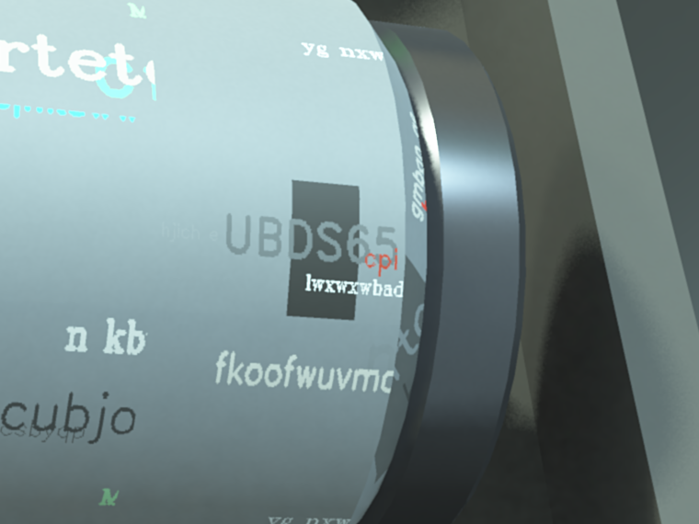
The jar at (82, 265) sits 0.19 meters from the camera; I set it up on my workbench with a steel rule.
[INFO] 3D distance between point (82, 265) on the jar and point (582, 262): 0.1 meters
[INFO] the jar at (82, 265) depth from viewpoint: 0.19 meters
